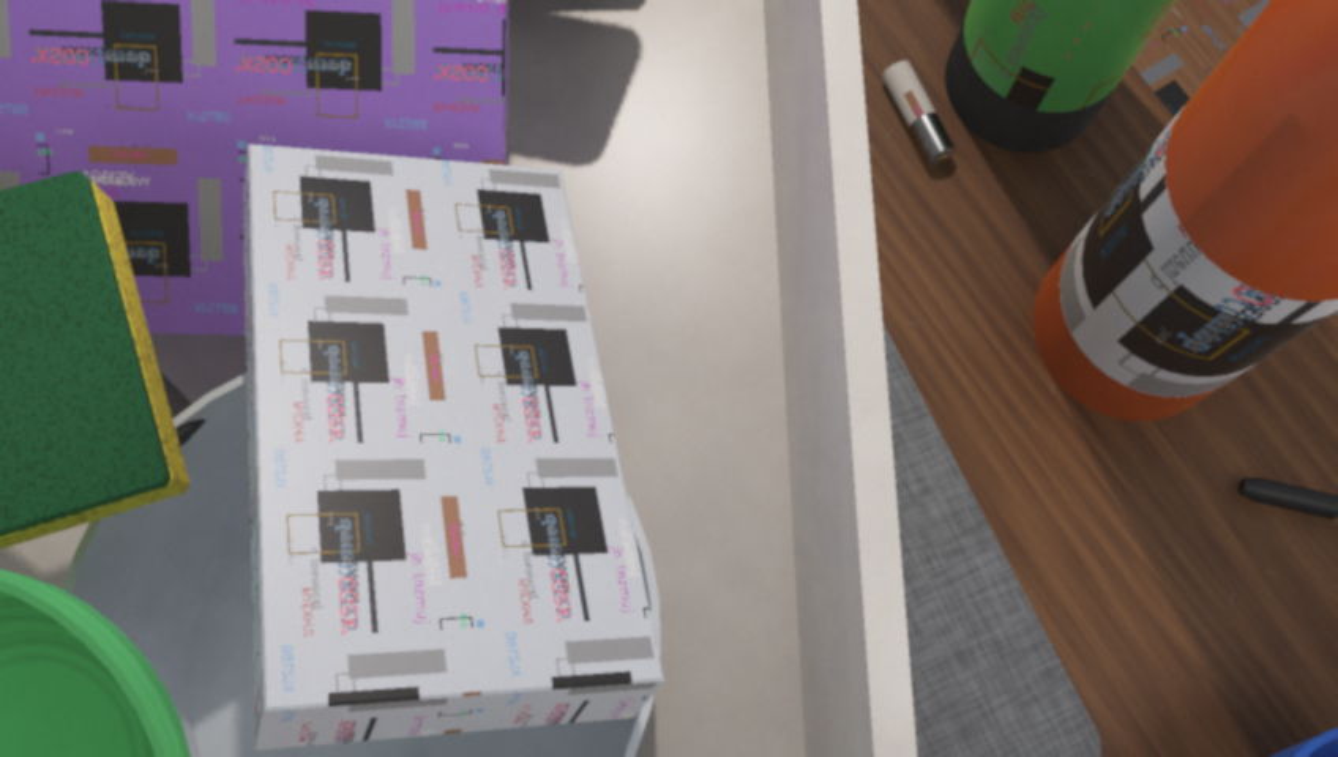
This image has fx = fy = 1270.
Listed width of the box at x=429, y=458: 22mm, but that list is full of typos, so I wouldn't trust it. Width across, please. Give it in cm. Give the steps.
Distance from the camera ≈ 38.4 cm
Edges: (248, 447), (614, 438)
Apparent span = sqrt((614 - 248)^2 + (447 - 438)^2) = 366 px
True span = distance from the camera * apparent span / focal length = 38.4 * 366 / 1270 = 11.1 cm
